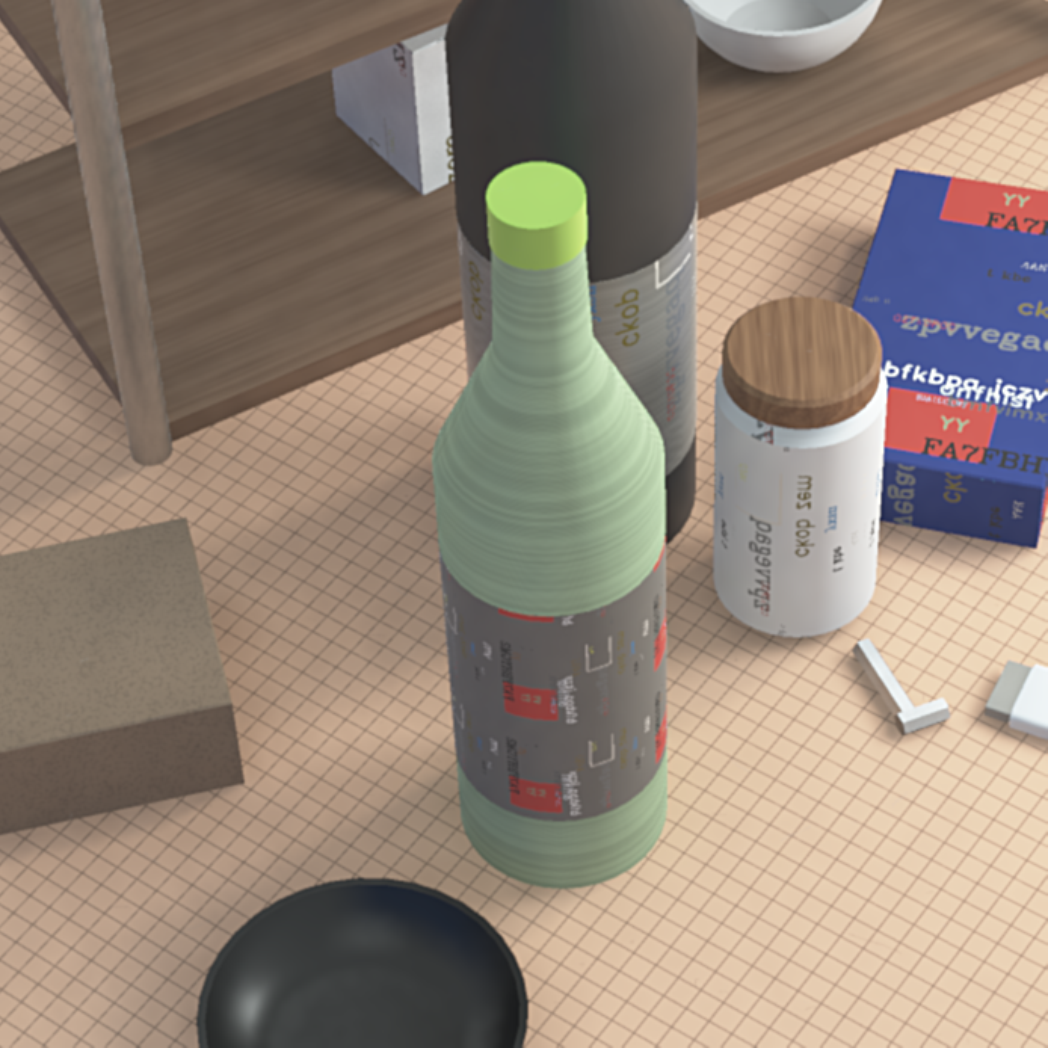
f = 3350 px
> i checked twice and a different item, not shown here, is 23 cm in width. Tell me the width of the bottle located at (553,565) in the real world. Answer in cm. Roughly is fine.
Approx. 7 cm.
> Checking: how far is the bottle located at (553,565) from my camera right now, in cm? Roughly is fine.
Approx. 108 cm.
